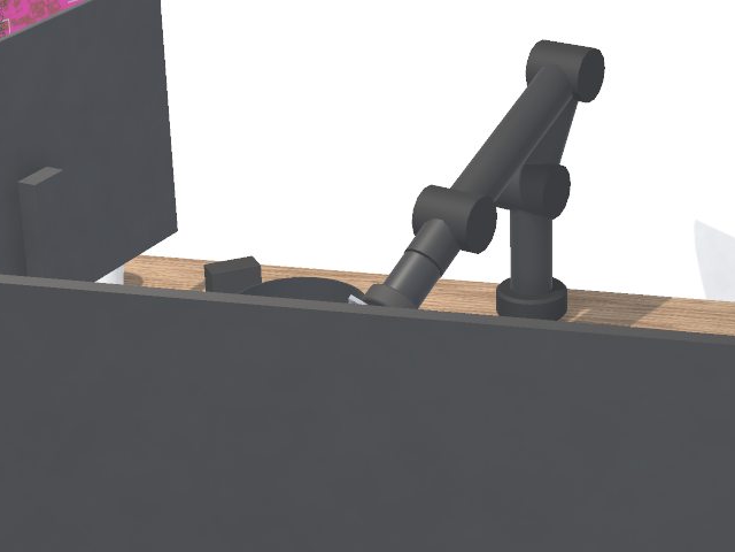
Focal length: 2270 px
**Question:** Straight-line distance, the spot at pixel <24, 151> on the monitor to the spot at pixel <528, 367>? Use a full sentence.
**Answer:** Between the spot at pixel <24, 151> on the monitor and the spot at pixel <528, 367>, the distance is 79 centimeters.

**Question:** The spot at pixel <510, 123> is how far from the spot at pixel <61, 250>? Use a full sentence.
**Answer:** In the real scene, the spot at pixel <61, 250> and the spot at pixel <510, 123> are separated by 56 centimeters, point to point.

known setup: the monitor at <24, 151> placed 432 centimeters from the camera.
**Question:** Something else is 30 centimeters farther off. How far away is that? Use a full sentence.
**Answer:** That would be 462 centimeters.

